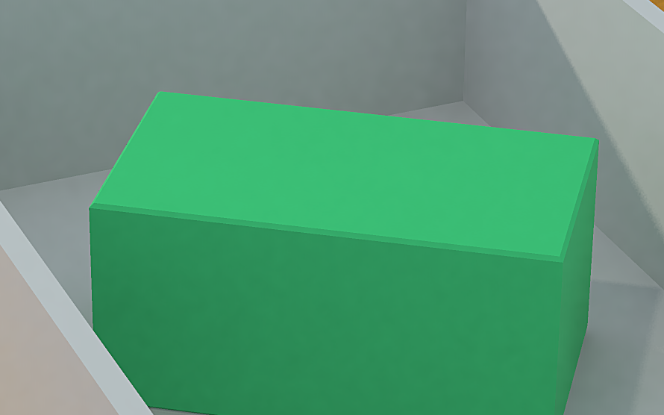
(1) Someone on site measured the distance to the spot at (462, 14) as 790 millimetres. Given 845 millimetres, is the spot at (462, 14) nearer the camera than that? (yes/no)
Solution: yes
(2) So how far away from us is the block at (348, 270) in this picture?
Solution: about 638 millimetres
